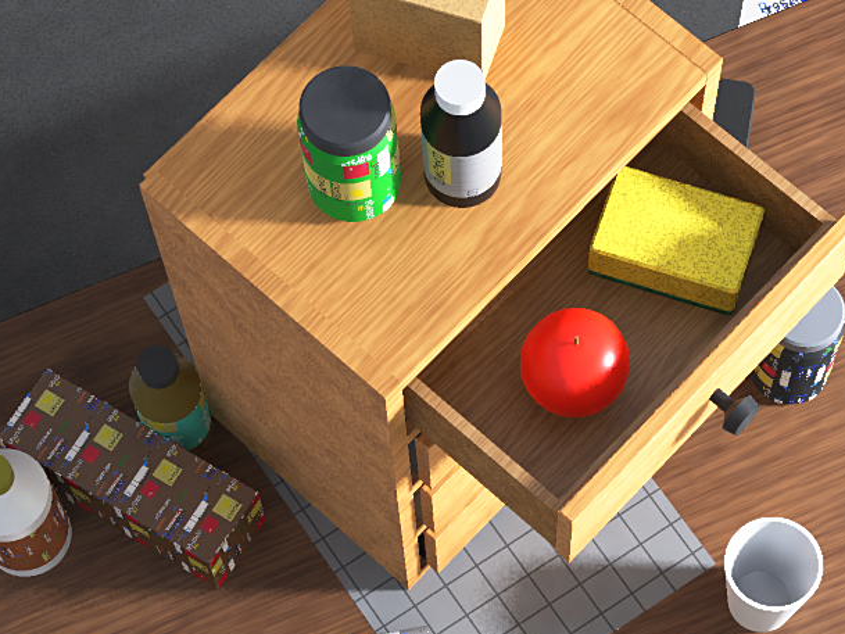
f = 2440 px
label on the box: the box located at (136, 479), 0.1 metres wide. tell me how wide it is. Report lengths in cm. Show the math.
Actual size ≈ 10.0 cm, as given
There's nothing to calculate: the width is 10.0 cm.
